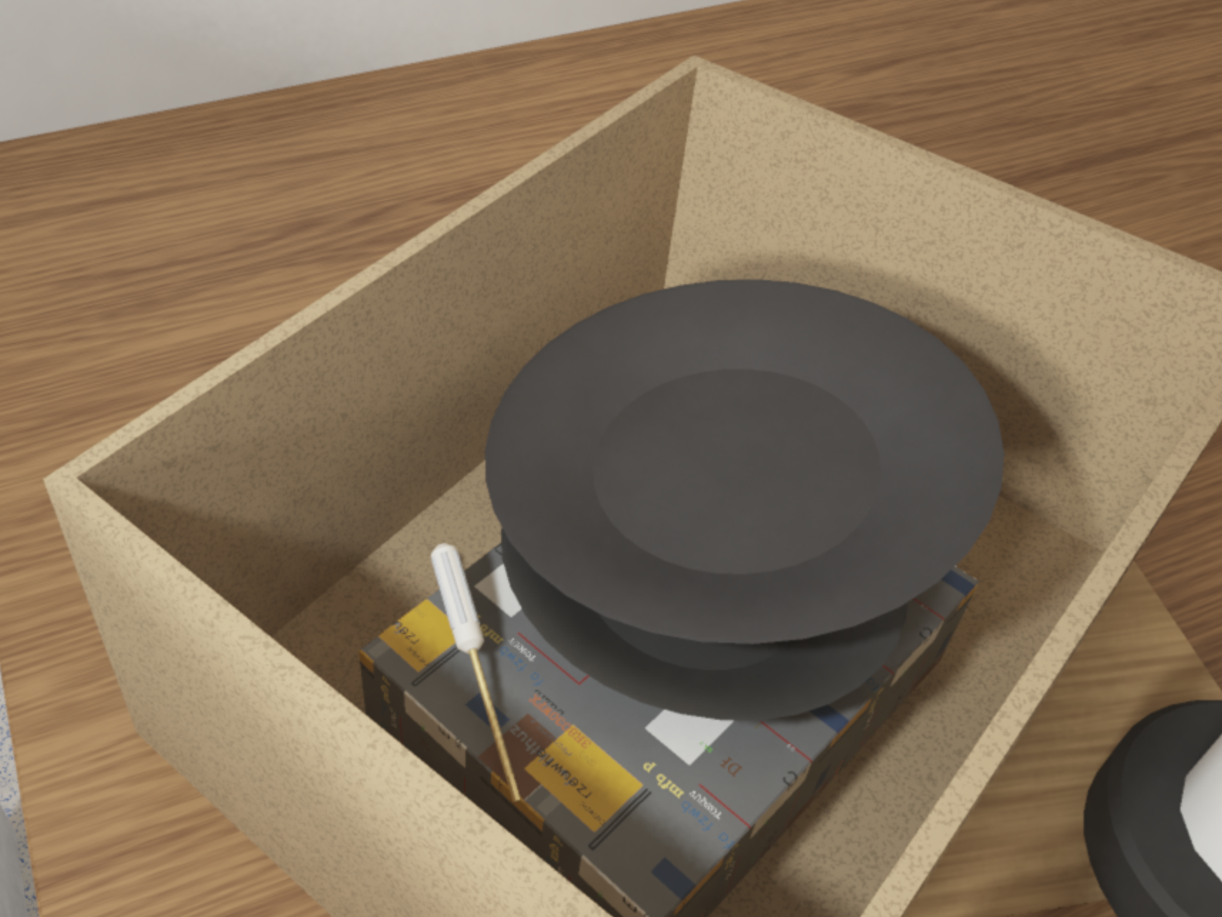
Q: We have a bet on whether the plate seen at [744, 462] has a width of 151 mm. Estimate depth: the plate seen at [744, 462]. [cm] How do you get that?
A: Real span ≈ 20.9 cm
Edge pixels: (486, 461), (1002, 461)
Apparent span = 1002 - 486 = 516 px
Focal length ≈ 1220 px
Depth = focal length × real span / apparent span = 1220 × 20.9 / 516 = 49.4 cm
